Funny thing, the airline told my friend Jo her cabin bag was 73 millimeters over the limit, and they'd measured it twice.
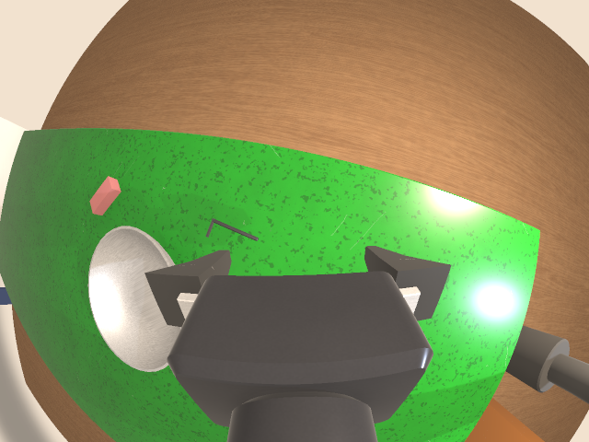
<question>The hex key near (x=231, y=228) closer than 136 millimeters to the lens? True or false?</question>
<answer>False.</answer>
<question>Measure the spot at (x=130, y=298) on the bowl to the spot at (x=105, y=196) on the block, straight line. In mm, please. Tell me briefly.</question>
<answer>approx 147 millimeters</answer>
